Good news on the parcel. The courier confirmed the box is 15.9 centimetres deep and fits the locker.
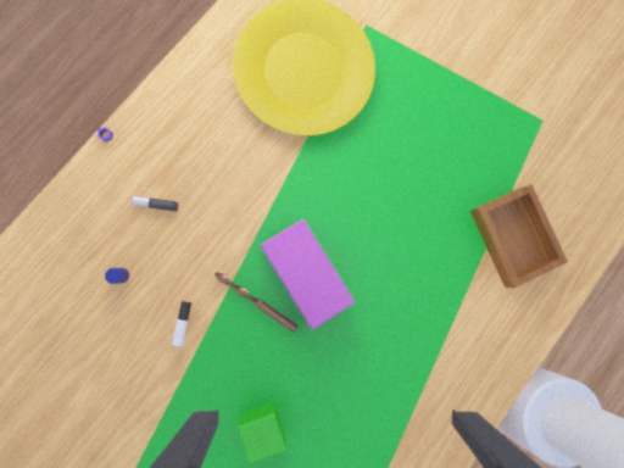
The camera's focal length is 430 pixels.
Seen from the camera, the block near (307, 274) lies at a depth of 41.3 centimetres.
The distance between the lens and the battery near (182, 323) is 42.5 centimetres.
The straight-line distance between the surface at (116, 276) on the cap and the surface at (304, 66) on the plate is 29 centimetres.
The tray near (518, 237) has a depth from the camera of 47.5 centimetres.
